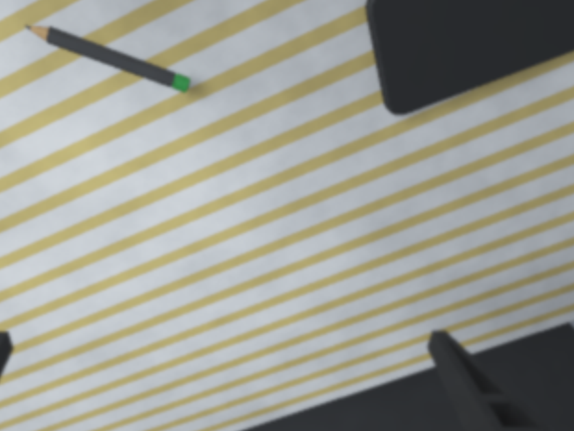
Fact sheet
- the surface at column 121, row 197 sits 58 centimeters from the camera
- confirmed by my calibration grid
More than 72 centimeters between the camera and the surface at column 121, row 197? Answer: No.
